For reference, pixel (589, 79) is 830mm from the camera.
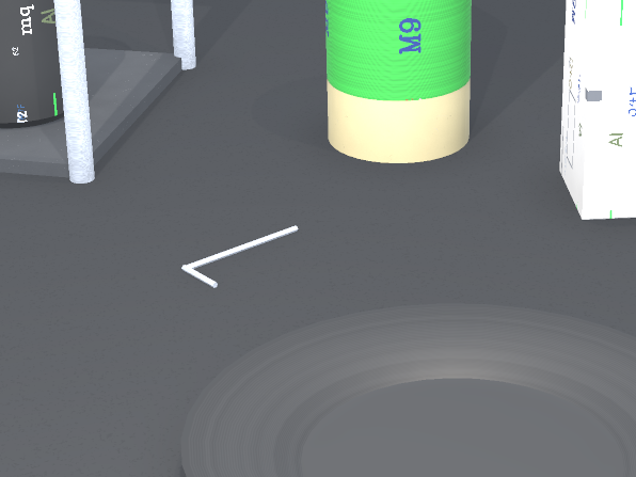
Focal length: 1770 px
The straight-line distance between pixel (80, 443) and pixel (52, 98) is 323mm.
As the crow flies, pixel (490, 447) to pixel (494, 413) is 25mm.
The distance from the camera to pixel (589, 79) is 830mm.
